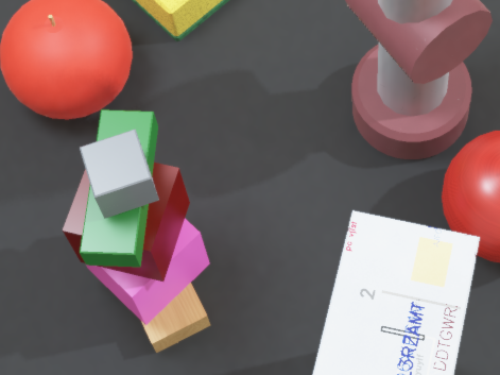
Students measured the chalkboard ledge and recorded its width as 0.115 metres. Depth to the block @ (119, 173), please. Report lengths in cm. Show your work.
Actual size ~ 2.9 cm
Endpoints: (90, 183), (147, 164)
Size in pixels = sqrt((147 - 90)**2 + (183 - 164)**2) = 60 px
Focal length ~ 1270 px
Depth = focal length * actual size / size in pixels = 1270 * 2.9 / 60 = 61.4 cm
